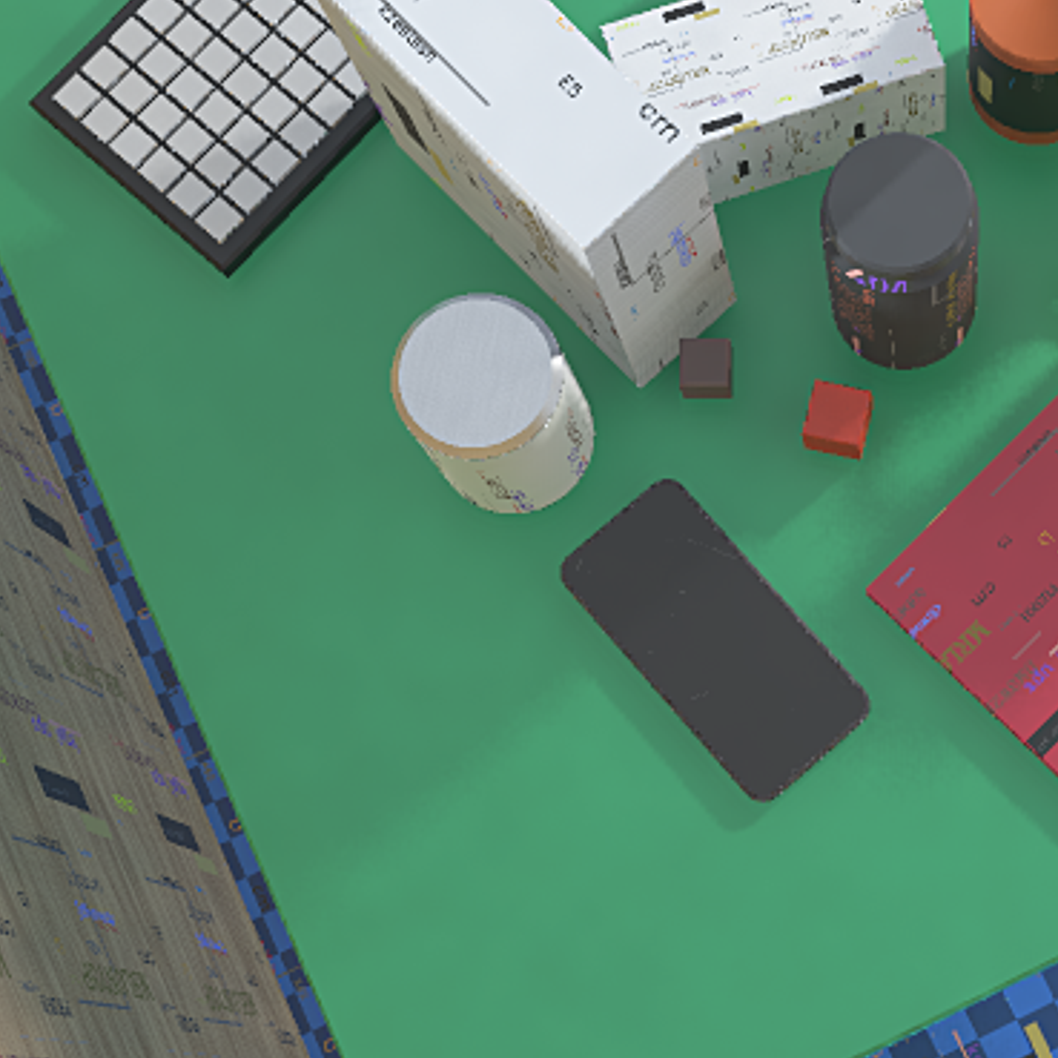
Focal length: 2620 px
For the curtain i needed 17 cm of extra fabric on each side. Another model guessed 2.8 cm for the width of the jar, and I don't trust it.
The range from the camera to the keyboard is 125.8 cm.
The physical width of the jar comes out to 6.5 cm.
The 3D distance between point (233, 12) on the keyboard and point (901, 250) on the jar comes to 38.4 cm.
